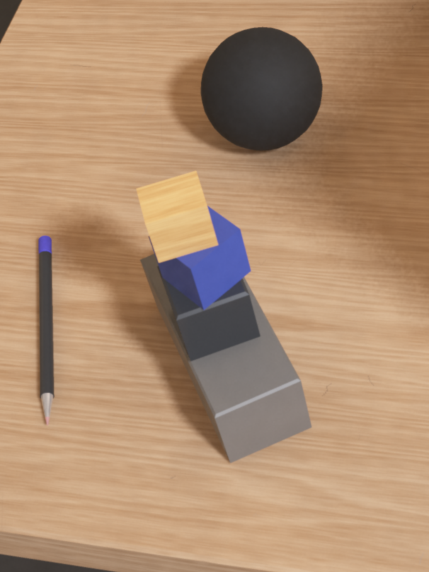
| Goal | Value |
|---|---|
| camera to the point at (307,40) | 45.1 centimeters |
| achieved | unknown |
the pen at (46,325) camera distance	62.6 centimeters
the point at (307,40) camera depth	73.8 centimeters
